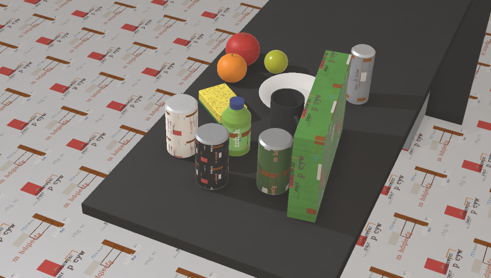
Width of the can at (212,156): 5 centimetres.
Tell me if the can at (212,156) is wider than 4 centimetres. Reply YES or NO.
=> YES
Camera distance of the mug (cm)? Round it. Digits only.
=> 123
